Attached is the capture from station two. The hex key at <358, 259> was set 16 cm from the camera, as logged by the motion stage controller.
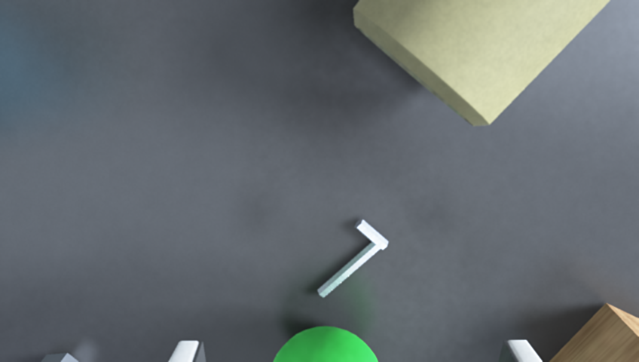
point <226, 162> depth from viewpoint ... 14.9 cm.
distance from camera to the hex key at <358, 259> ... 16 cm.
